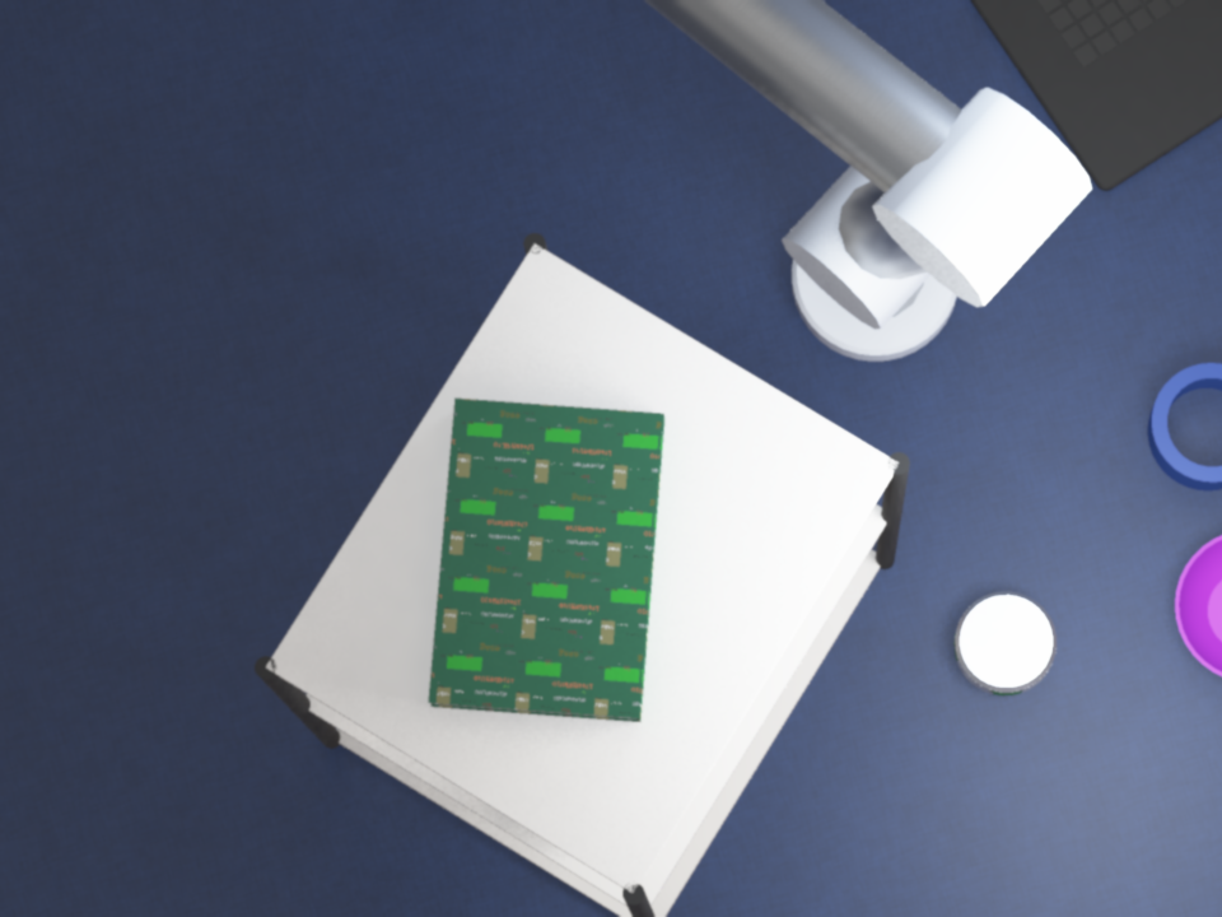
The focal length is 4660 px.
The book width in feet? 0.5 feet.
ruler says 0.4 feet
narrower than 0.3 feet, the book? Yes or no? No.
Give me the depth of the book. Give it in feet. 8.9 feet.
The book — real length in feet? 0.6 feet.
